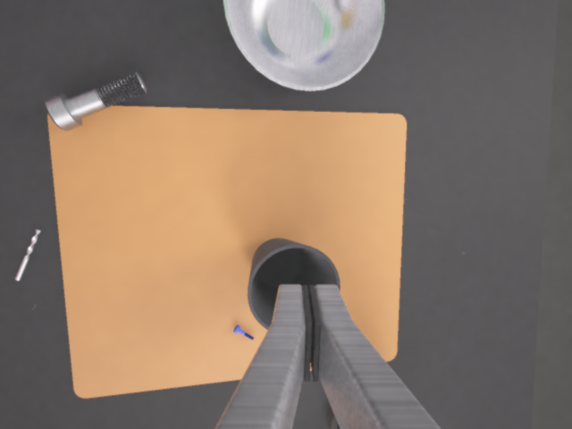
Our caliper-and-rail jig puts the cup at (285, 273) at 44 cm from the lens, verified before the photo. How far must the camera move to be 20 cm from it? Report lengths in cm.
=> 24
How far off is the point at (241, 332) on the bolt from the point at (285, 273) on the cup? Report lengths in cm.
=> 9.4
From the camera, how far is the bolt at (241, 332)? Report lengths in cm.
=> 43.6
